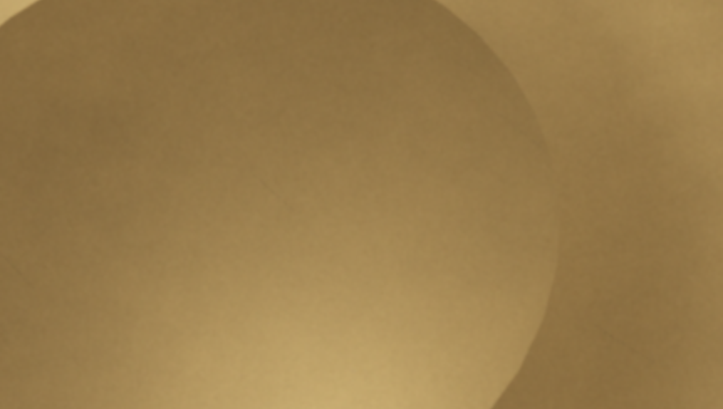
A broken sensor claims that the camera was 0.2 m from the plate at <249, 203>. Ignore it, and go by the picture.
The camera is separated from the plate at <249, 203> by 0.25 m.
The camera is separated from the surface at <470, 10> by 0.27 m.
